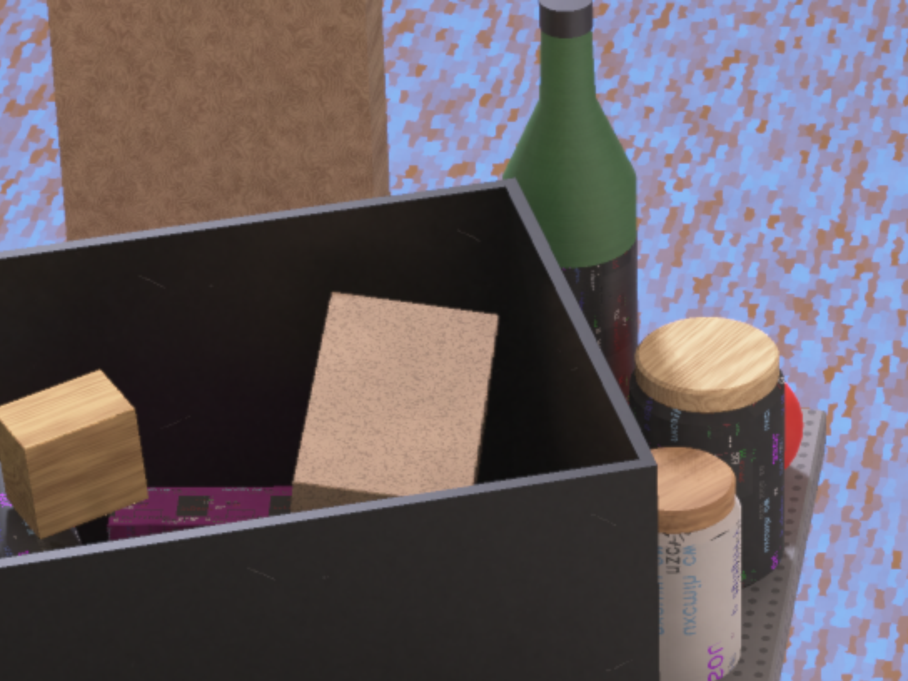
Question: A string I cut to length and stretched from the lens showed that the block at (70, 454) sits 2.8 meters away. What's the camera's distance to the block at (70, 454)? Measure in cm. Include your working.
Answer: Distance = 280.0 cm (as stated)
No estimate is needed, so the answer is 280.0 cm.
